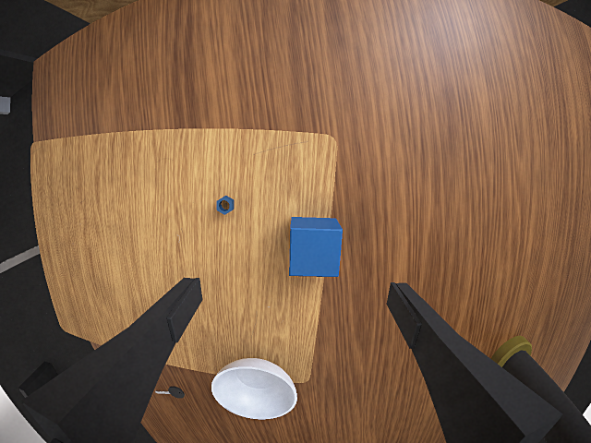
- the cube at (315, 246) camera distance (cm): 23
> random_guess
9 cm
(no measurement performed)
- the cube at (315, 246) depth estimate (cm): 23
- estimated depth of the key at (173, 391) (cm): 34
